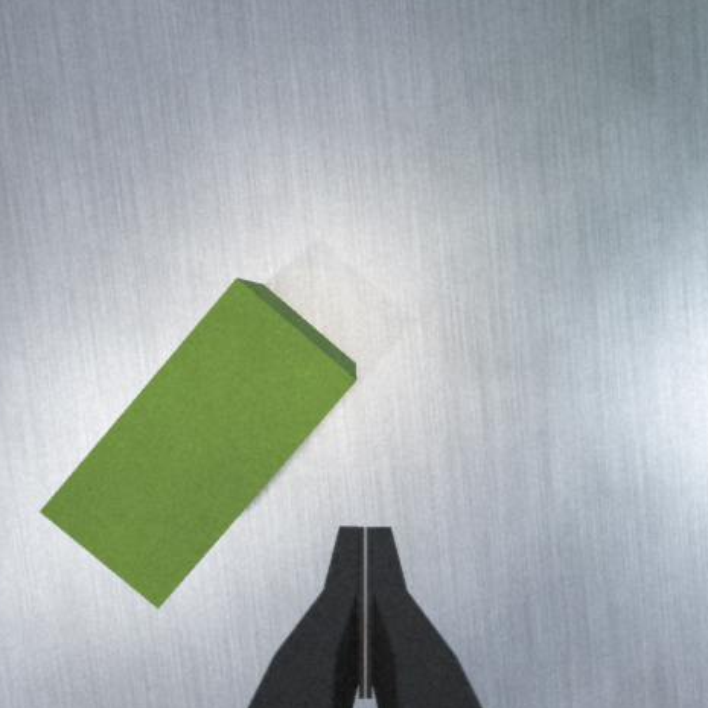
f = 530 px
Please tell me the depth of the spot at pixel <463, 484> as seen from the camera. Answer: 247 millimeters
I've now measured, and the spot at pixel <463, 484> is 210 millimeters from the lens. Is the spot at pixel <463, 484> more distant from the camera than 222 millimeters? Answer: no
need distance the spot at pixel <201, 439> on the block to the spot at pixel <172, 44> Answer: 147 millimeters
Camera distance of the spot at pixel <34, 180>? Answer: 199 millimeters
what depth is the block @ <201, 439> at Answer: 161 millimeters
